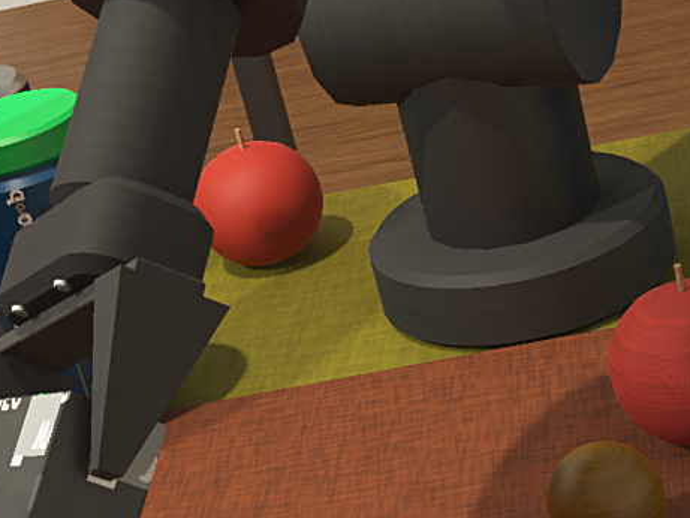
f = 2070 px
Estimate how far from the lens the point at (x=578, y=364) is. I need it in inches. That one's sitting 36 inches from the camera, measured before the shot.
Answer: Depth: 36 inches.
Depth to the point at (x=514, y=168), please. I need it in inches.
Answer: It's 37.2 inches away.
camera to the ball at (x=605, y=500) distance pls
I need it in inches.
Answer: 29.2 inches.
